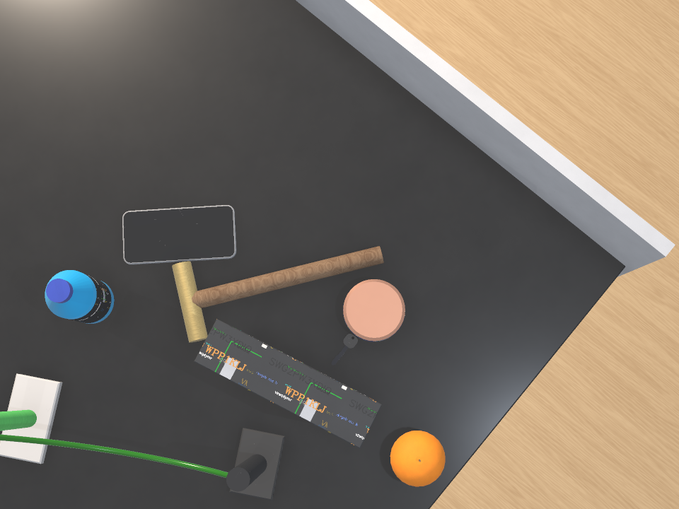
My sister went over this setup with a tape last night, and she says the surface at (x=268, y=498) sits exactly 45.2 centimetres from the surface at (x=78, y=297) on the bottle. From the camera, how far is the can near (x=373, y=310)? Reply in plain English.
The can near (x=373, y=310) is at a depth of 156 centimetres.

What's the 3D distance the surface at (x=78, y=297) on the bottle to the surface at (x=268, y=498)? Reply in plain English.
From the surface at (x=78, y=297) on the bottle to the surface at (x=268, y=498) it is 45.2 centimetres.

